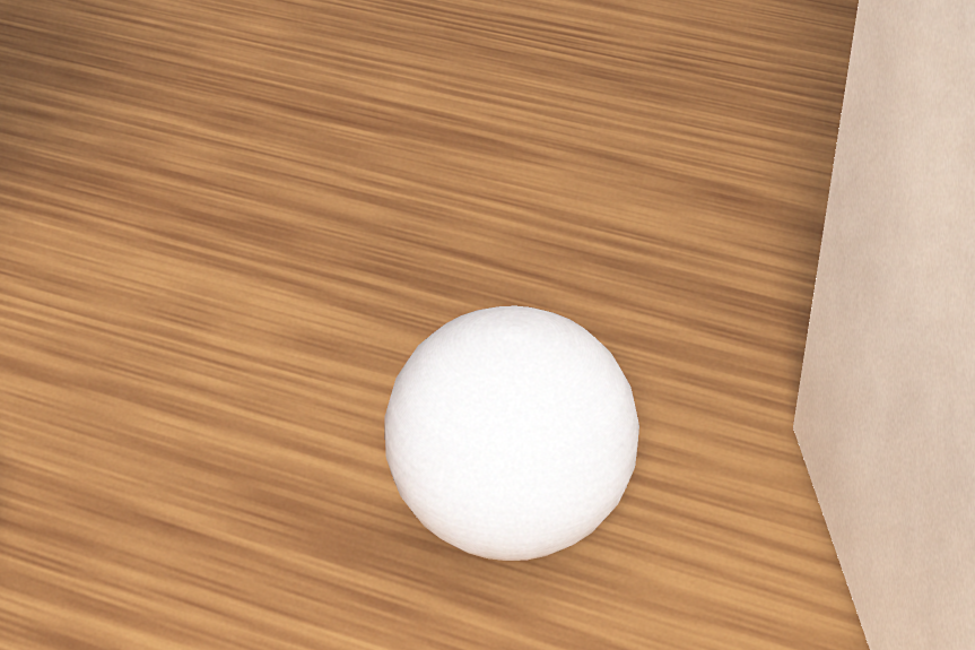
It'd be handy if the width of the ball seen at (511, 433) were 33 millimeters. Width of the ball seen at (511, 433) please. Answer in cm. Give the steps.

Depth: about 32.4 cm
Edges: (385, 433), (637, 433)
Apparent size = 637 - 385 = 252 px
Focal length: about 1940 px
Actual size = depth * apparent size / focal length = 32.4 * 252 / 1940 = 4.2 cm
